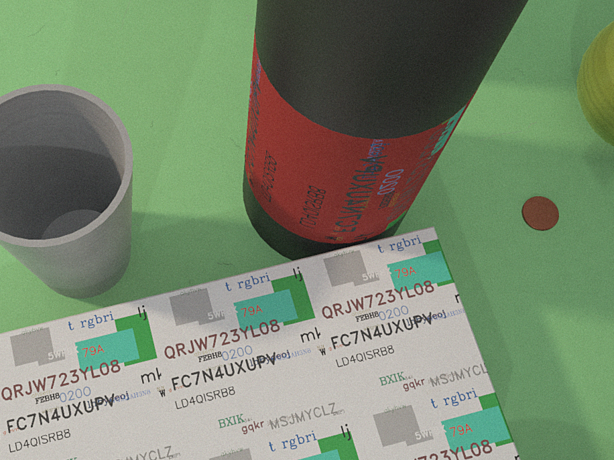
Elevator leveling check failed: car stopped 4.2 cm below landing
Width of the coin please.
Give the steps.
Depth ~ 46.9 cm
Opposite edges: (527, 200), (553, 226)
Span in pixels = sqrt((553 - 527)**2 + (226 - 200)**2) = 37 px
Focal length ~ 880 px
True span = depth * span in pixels / focal length = 46.9 * 37 / 880 = 2.0 cm
